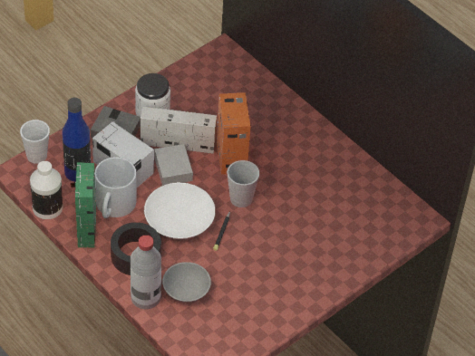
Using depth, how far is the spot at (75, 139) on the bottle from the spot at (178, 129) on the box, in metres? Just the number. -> 0.25
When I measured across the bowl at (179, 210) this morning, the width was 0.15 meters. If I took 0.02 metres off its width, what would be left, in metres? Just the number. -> 0.13
